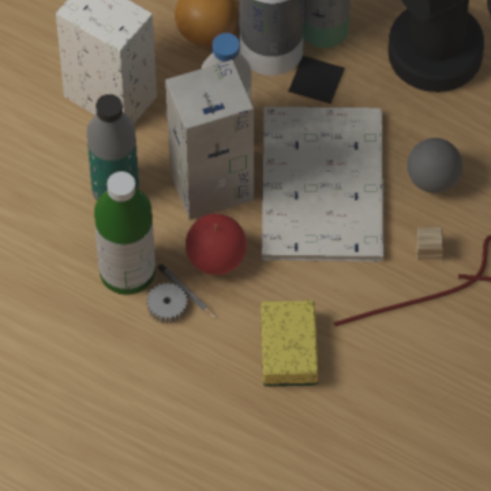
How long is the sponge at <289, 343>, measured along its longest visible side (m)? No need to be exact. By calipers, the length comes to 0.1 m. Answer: 0.1
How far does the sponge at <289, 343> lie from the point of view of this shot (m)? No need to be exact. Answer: 3.4
